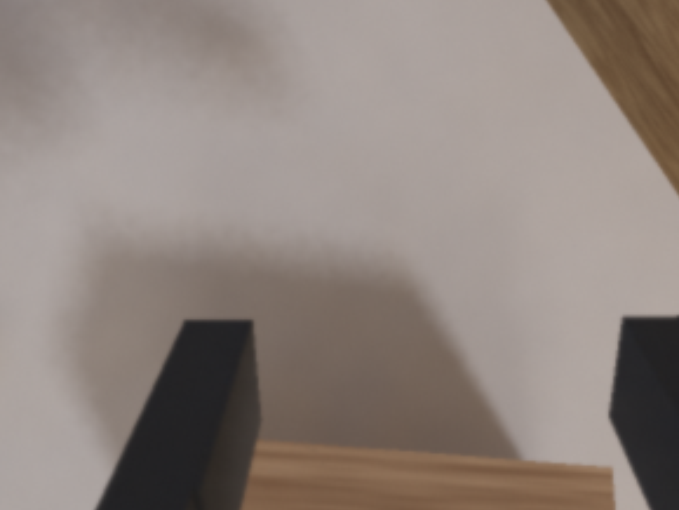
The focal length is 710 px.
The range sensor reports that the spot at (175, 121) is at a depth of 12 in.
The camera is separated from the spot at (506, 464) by 8.4 in.
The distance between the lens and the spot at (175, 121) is 12 in.
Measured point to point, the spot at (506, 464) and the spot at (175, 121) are 7.6 in apart.
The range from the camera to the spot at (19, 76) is 11.9 in.
